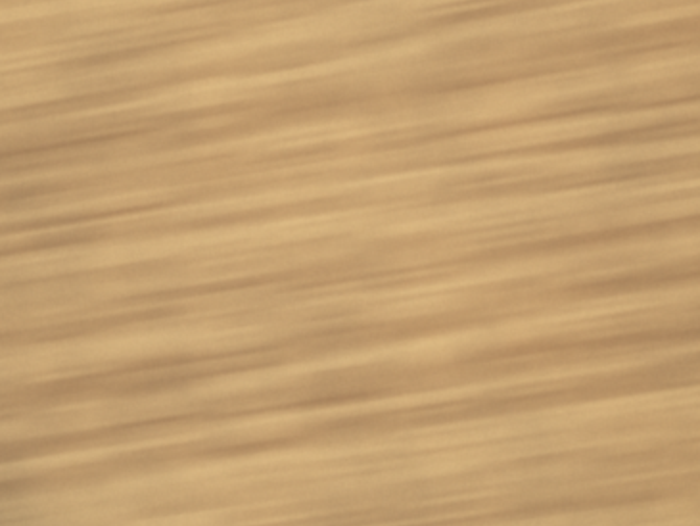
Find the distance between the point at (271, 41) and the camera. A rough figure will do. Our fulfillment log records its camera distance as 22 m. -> It looks closer to 22 cm, so I'd double-check that 22 m.
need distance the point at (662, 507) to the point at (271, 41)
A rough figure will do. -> 20 cm
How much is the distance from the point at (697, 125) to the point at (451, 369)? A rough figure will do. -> 11 cm
